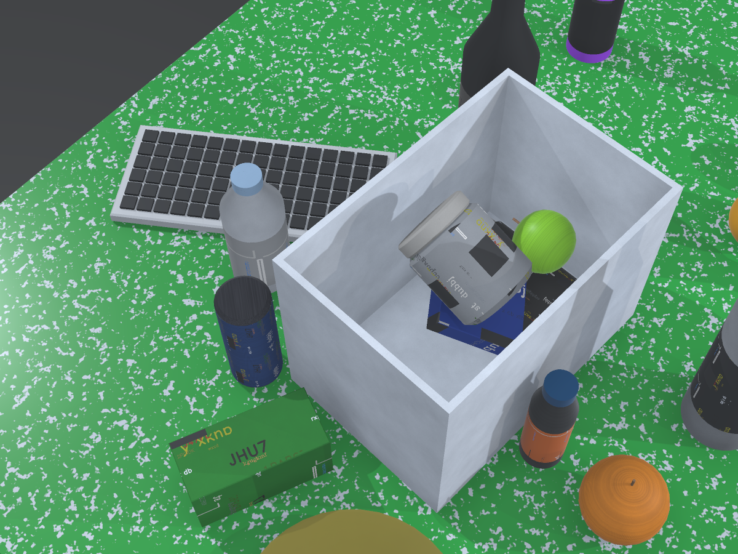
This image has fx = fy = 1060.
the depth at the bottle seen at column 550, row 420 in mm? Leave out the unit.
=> 934
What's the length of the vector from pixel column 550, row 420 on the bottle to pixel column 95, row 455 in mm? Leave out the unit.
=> 438
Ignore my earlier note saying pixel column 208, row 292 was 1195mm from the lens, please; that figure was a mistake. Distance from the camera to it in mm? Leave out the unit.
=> 1129
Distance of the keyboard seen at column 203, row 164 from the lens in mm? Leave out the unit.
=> 1199
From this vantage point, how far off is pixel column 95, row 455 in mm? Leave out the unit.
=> 1032
